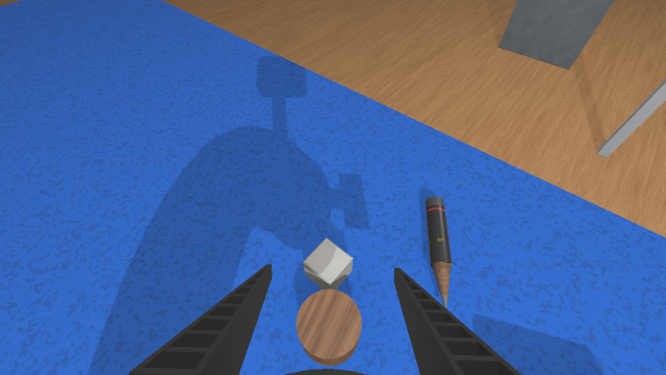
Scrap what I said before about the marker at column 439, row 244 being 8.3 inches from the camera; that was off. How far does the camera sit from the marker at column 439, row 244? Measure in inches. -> 9.1 inches
